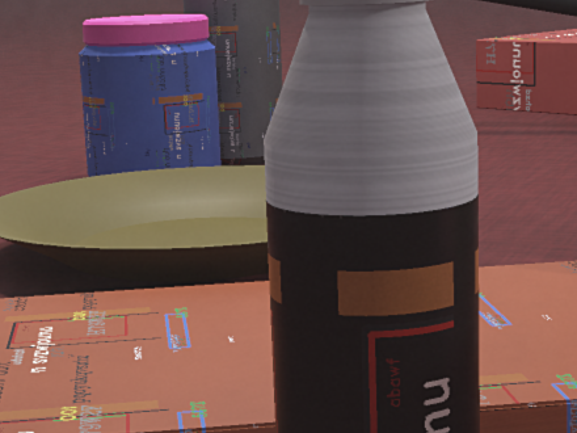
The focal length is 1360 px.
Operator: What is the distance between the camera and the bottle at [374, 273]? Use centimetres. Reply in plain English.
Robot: That's 29.2 centimeters.
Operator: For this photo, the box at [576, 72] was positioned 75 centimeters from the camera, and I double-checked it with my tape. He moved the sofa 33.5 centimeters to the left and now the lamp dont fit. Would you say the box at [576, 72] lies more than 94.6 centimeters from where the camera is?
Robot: no
